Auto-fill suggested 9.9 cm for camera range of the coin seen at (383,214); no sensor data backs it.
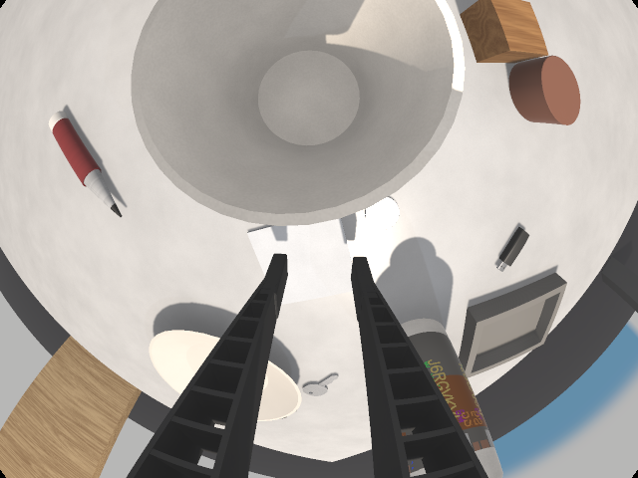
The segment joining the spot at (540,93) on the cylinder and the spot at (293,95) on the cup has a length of 13.7 cm.
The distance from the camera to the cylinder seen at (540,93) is 7.6 cm.
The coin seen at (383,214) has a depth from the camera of 13.7 cm.
